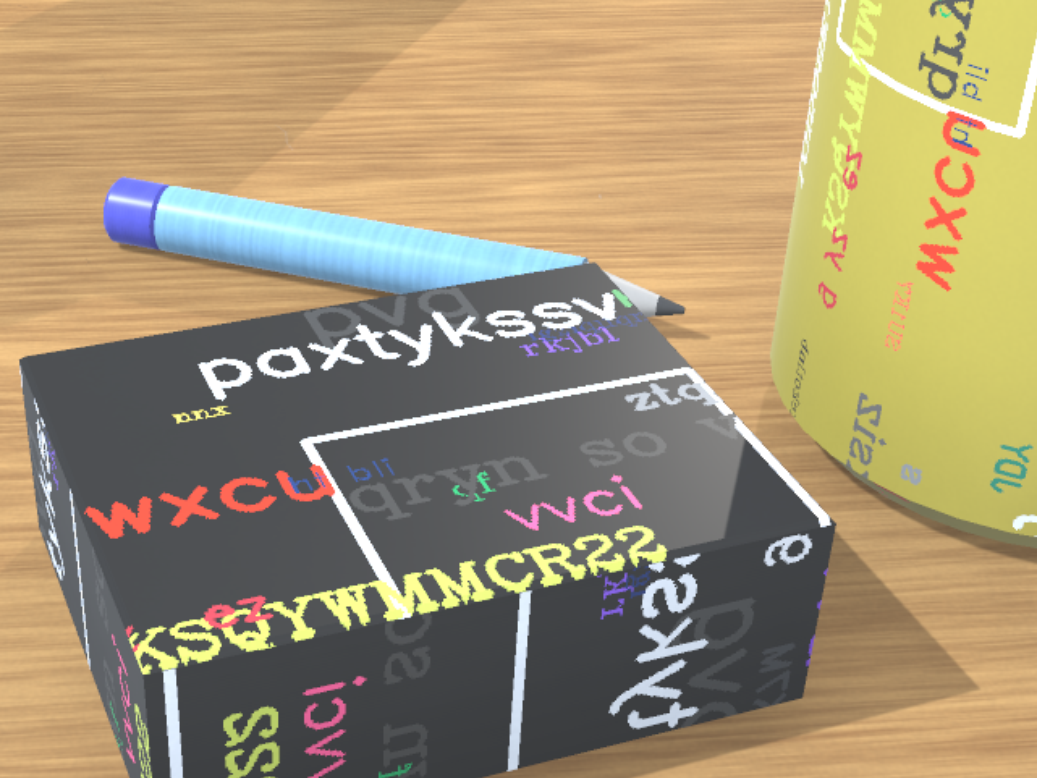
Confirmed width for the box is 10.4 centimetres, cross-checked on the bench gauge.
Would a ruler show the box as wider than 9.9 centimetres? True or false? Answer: true
